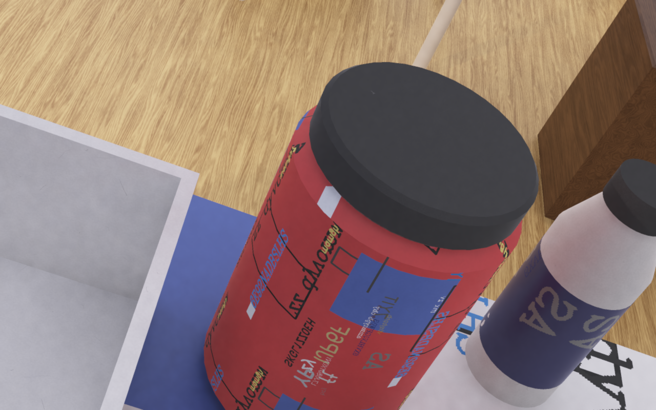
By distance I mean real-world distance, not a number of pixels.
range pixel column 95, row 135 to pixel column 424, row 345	119 centimetres
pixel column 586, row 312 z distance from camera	38 centimetres
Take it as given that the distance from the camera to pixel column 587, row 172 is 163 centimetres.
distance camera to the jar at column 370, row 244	29 centimetres
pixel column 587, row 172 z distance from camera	163 centimetres
